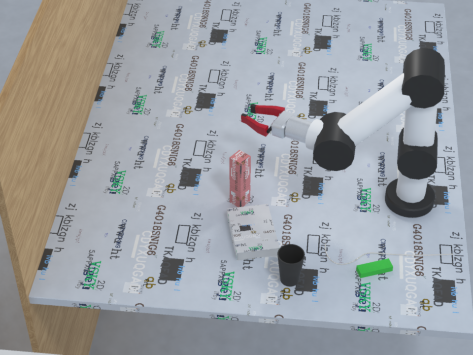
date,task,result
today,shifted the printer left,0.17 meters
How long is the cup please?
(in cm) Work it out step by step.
Depth: about 261.0 cm
Edge pixels: (291, 244), (291, 286)
Size in the image = 286 - 244 = 42 px
Focal length: about 970 px
True size = depth * size in the image / focal length = 261.0 * 42 / 970 = 11.3 cm
